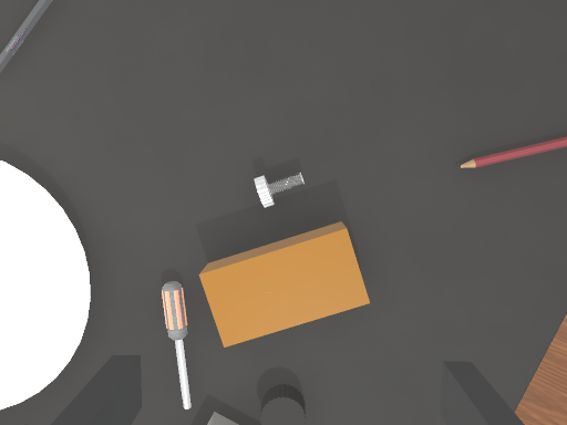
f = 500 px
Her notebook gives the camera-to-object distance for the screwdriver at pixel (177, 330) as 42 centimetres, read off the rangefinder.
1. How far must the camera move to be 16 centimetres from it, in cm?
26
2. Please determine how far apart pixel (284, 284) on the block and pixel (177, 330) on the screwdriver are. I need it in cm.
10.5
